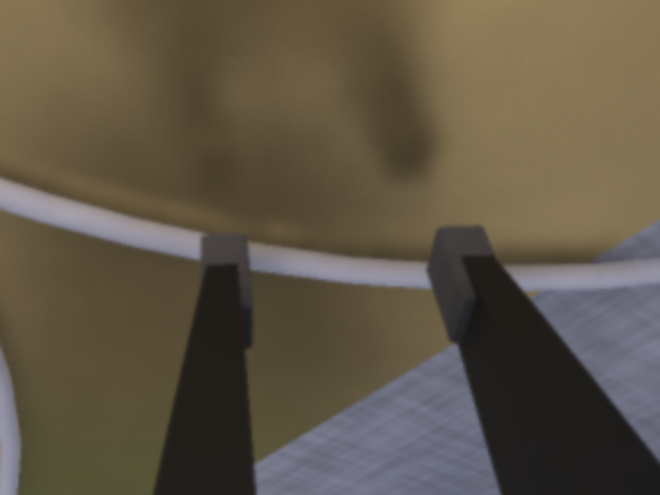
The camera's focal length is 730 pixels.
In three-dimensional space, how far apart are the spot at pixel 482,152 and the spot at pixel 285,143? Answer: Straight line: 4cm.
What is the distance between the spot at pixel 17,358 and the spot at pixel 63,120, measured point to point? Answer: approx 7cm
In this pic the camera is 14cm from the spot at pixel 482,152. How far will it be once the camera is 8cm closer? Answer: That comes to 6cm.
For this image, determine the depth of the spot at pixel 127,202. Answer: The camera is 13cm from the spot at pixel 127,202.
